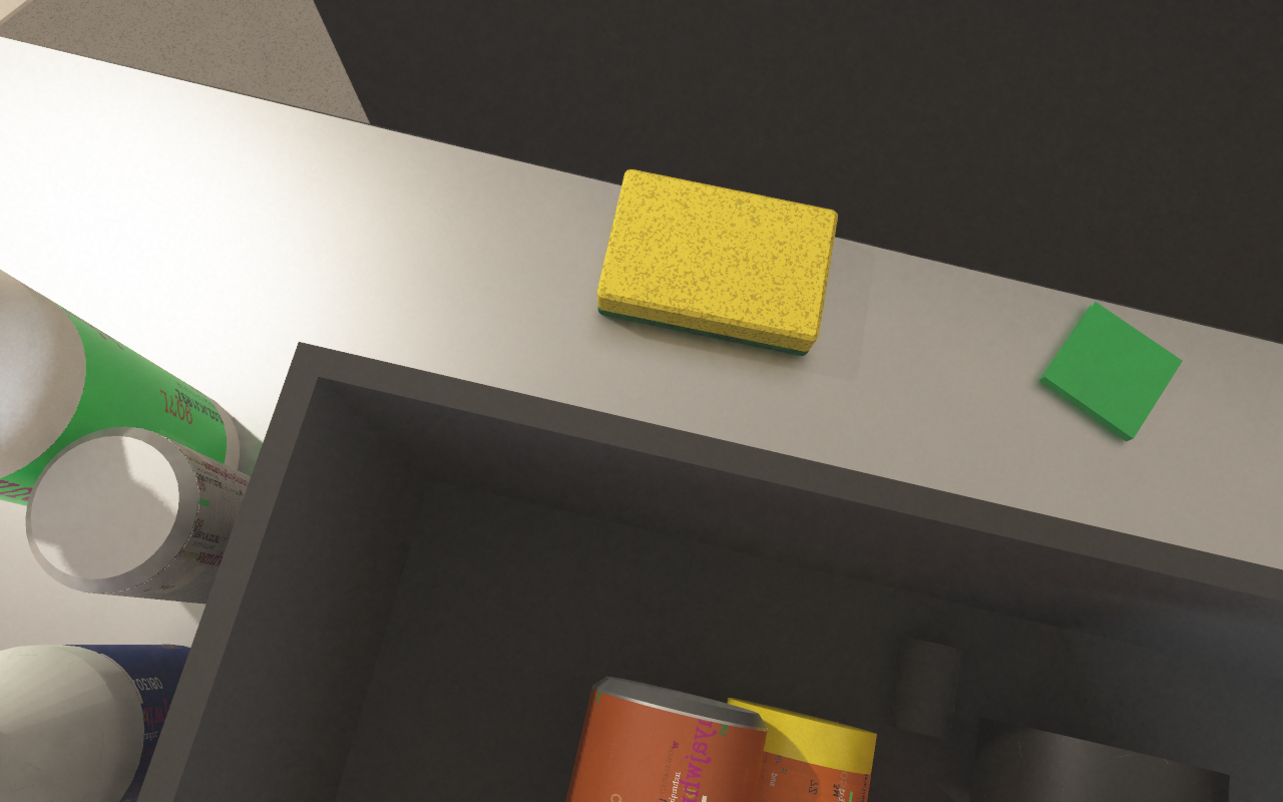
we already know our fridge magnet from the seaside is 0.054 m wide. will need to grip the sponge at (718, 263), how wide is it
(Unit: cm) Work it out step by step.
Distance from the camera ≈ 43.3 cm
Edge pixels: (703, 334), (733, 189)
Size in the image = sqrt((733 - 703)^2 + (334 - 189)^2) = 148 px
Focal length ≈ 890 px
Real size = distance from the camera * size in the image / focal length = 43.3 * 148 / 890 = 7.2 cm
